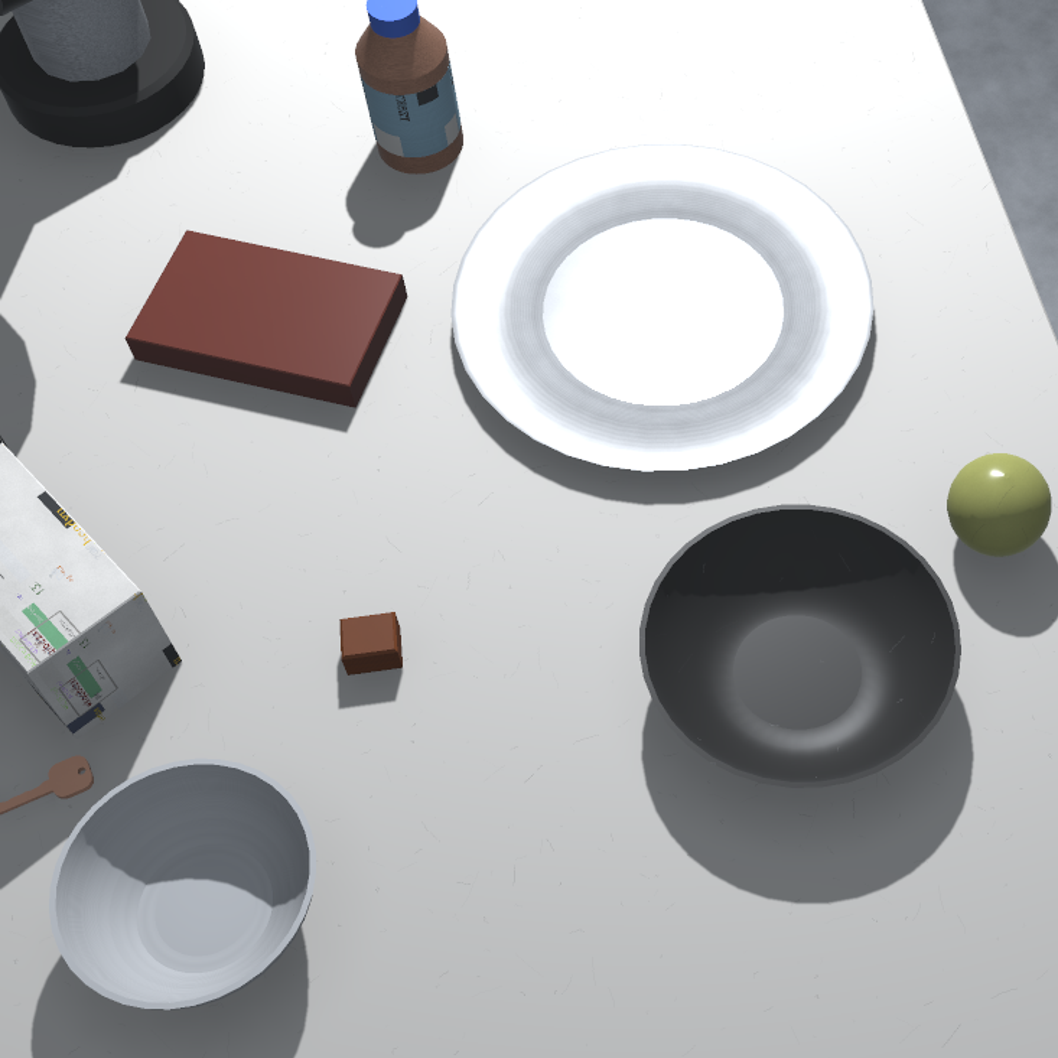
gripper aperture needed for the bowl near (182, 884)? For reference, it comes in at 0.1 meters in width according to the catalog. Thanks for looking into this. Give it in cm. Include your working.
Actual size = 10.0 cm (your figure)
Answer: 10.0 cm
